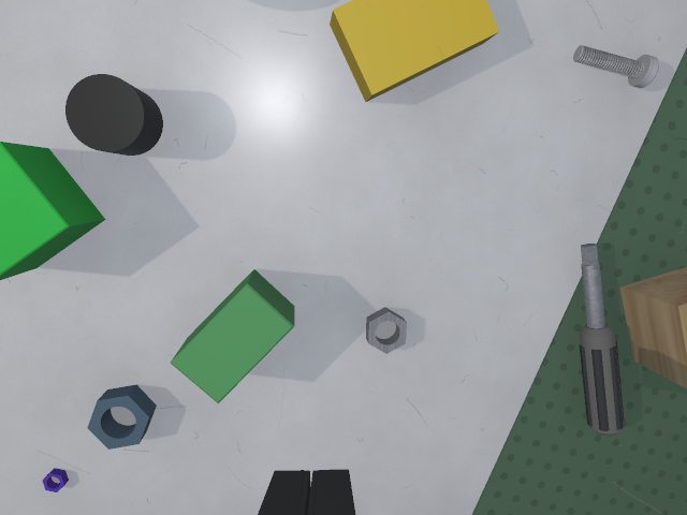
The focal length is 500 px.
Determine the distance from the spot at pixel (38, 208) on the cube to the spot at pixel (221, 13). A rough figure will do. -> 12cm.
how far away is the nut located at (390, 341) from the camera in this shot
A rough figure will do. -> 26cm.
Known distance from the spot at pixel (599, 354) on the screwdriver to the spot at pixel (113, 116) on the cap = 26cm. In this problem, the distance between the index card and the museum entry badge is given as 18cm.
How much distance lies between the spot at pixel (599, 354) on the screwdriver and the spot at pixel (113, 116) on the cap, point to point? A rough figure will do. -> 26cm.
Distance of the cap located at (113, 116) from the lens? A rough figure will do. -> 21cm.
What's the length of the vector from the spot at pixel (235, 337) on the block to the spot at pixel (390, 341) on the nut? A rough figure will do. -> 8cm.
